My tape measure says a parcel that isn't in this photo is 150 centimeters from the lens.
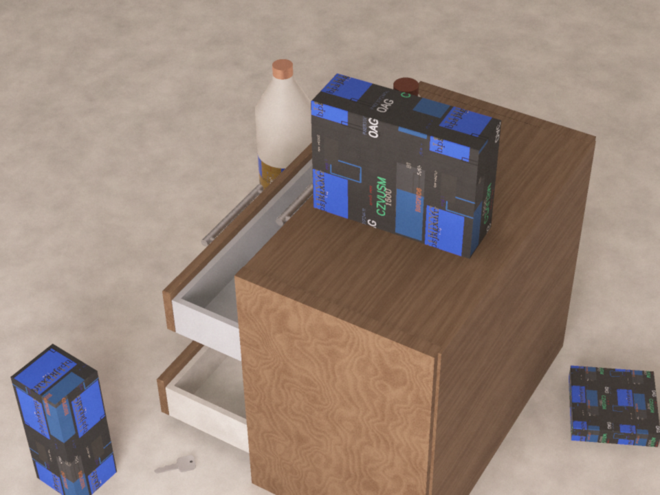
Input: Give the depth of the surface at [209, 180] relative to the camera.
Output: 212 centimeters
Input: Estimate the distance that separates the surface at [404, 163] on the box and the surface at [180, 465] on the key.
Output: 55 centimeters
